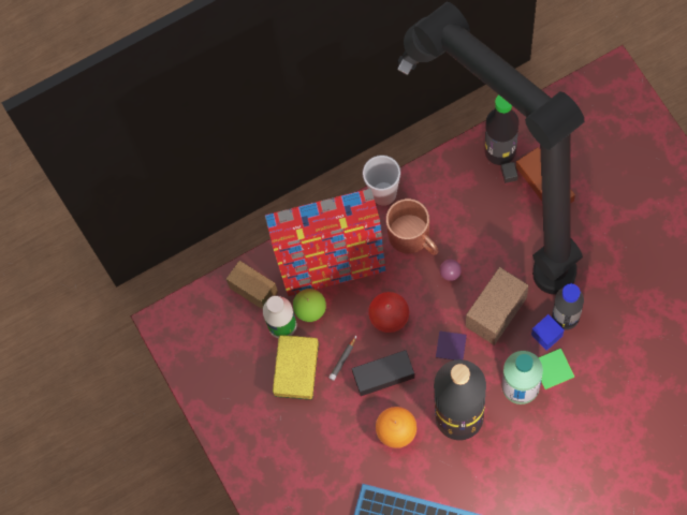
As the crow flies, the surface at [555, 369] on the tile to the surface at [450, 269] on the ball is 0.26 metres.
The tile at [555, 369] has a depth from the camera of 3.06 metres.
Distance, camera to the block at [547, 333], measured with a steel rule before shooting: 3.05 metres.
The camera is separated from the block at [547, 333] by 3.05 metres.
